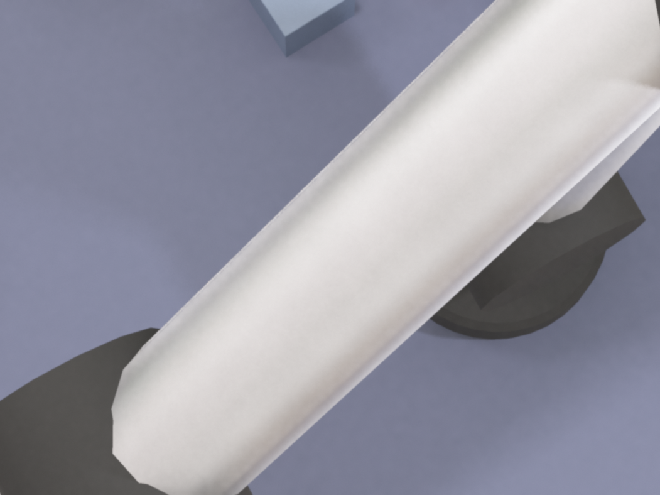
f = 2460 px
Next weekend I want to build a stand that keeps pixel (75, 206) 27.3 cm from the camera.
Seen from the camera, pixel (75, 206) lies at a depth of 128 cm.
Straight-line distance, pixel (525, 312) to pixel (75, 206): 24.1 cm.
